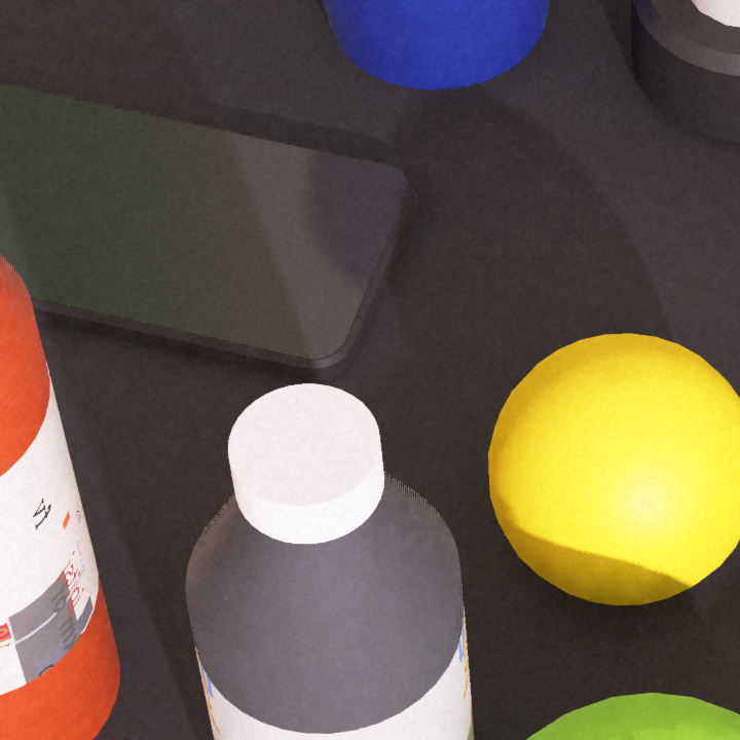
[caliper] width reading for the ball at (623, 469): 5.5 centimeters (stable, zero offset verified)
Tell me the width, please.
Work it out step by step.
Real size = 5.5 cm, as given
No estimate is needed, so the answer is 5.5 cm.
